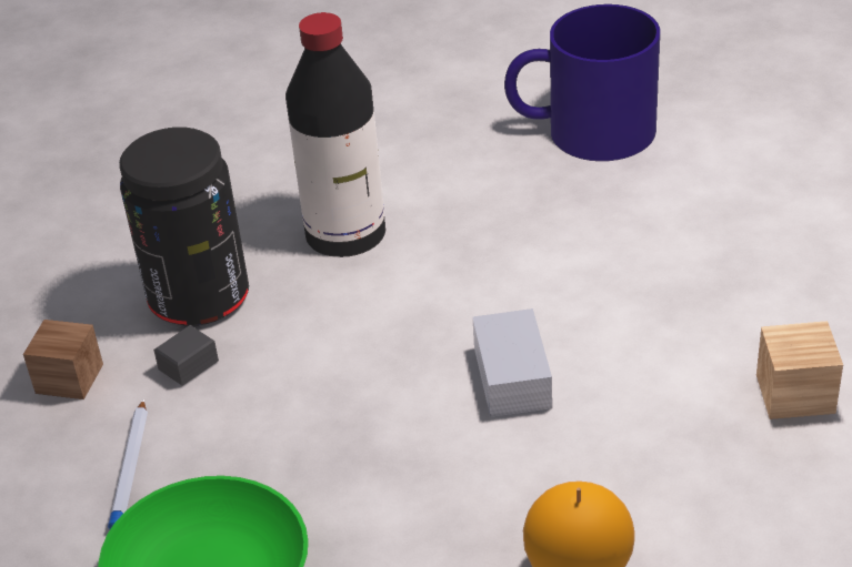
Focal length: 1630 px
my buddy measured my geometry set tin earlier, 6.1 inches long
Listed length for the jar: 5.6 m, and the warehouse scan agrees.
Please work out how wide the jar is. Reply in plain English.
Looks like 2.9 inches.
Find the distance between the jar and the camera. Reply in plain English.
That's 44.7 inches.
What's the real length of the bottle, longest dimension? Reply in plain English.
7.4 inches.
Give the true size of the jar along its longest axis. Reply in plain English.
That 5.6 m doesn't fit this picture. I'd estimate 5.6 inches.
